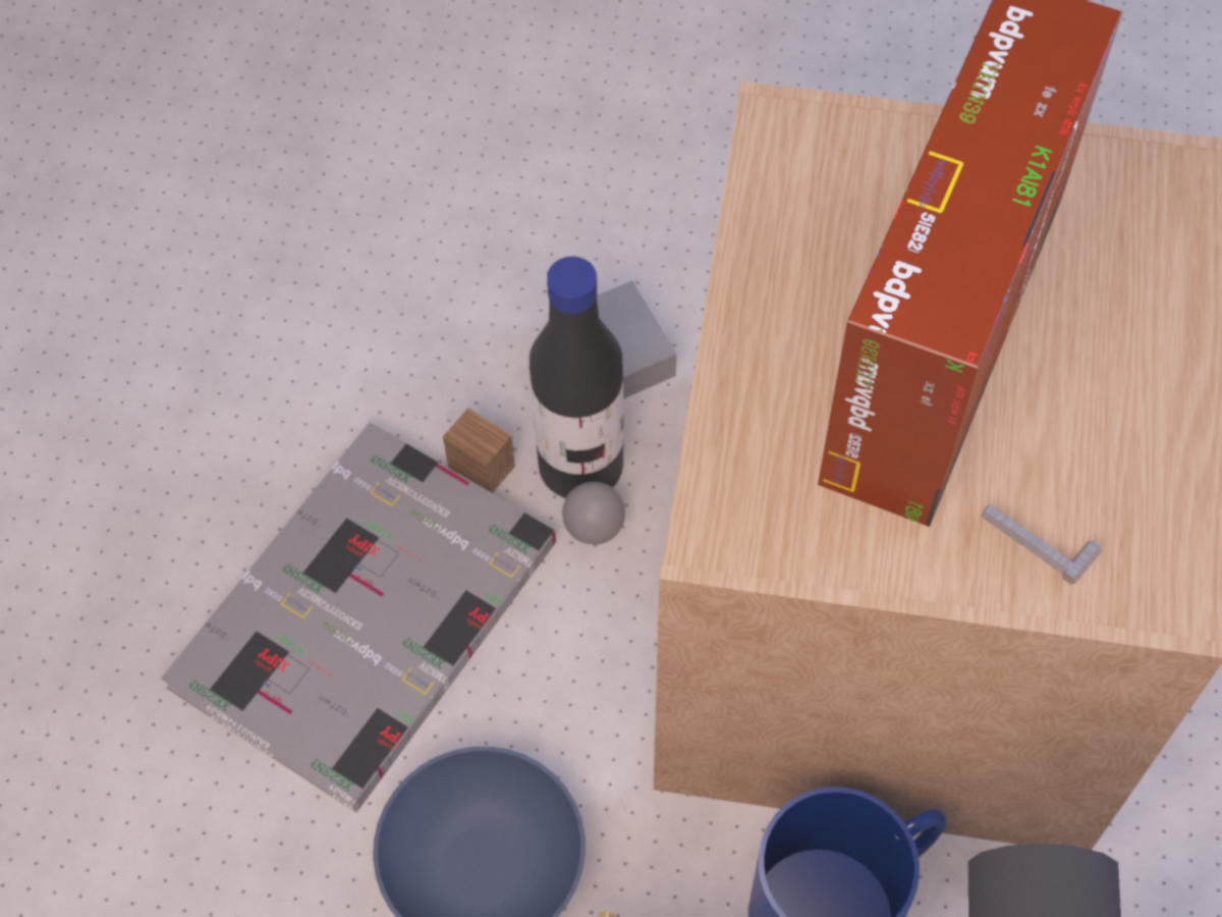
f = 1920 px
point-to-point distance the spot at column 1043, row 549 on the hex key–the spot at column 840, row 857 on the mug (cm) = 33.4
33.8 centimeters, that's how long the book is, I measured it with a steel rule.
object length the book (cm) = 33.8
